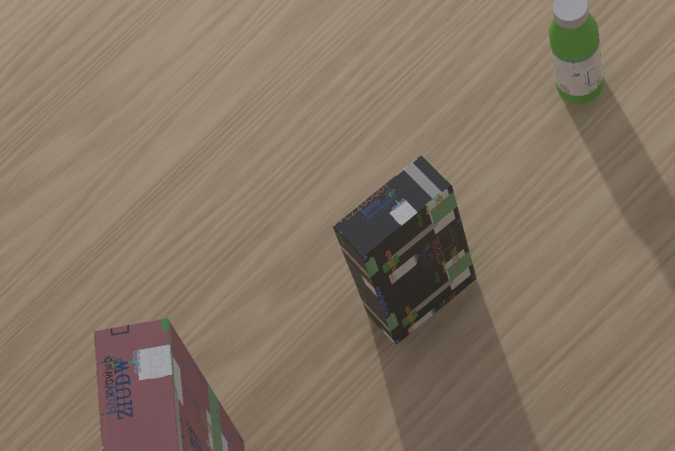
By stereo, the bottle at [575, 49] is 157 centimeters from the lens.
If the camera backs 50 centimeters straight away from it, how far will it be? 207 centimeters
